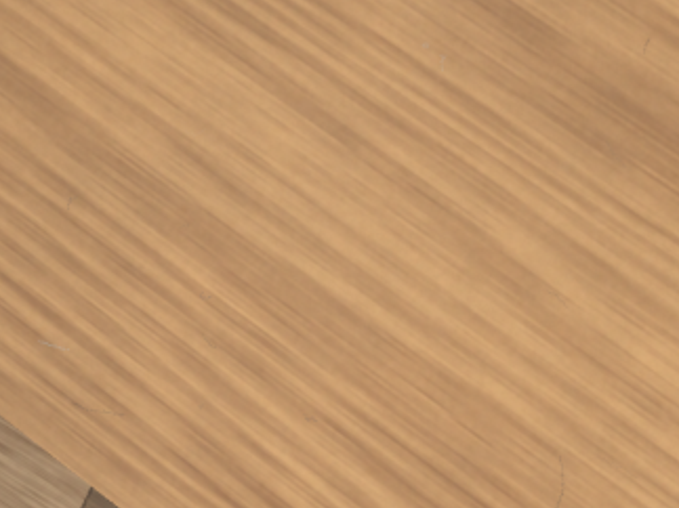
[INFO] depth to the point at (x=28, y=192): 43.5 cm
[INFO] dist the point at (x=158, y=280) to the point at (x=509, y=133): 12.4 cm
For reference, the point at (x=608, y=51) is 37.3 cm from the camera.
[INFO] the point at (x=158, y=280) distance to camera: 42.2 cm
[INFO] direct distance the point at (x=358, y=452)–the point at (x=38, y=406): 11.3 cm
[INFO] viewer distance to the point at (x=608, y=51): 37.3 cm
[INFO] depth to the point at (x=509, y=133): 38.3 cm
